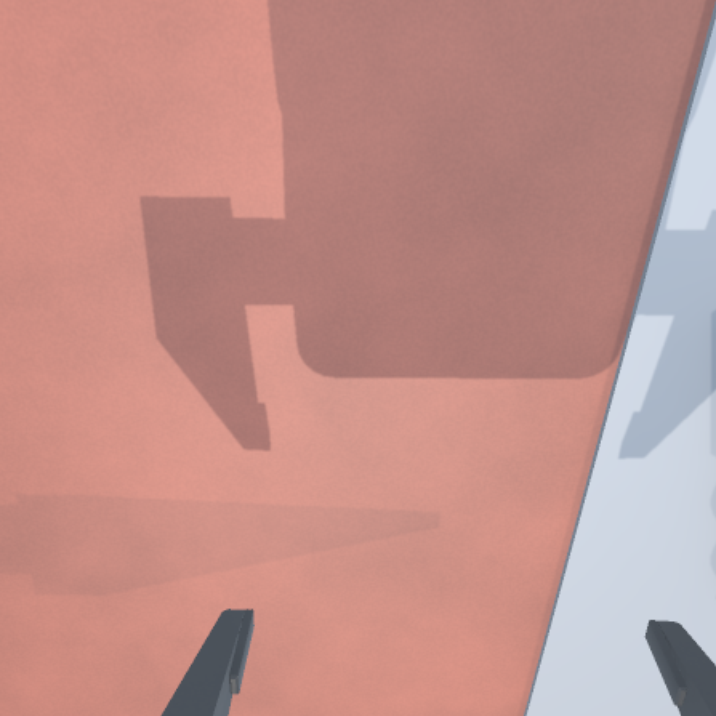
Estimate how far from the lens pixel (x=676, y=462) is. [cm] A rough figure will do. approximately 17 cm
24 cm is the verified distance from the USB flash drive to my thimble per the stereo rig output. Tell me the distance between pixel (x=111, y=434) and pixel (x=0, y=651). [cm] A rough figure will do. approximately 8 cm
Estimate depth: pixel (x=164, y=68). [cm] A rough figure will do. approximately 14 cm
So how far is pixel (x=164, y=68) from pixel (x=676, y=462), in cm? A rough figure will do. approximately 14 cm
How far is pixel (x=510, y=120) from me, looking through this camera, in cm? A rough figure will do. approximately 14 cm
